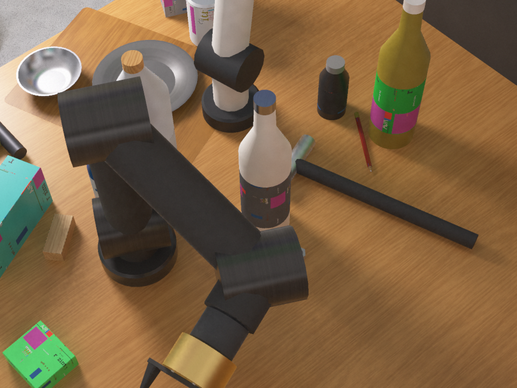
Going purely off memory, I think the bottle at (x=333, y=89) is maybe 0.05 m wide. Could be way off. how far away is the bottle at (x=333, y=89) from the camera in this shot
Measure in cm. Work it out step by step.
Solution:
Real size ≈ 4.8 cm
Edges: (318, 86), (348, 88)
Apparent size = √((348 - 318)² + (88 - 86)²) = 30 px
Focal length ≈ 870 px
Depth = focal length · real size / apparent size = 870 · 4.8 / 30 = 139.2 cm
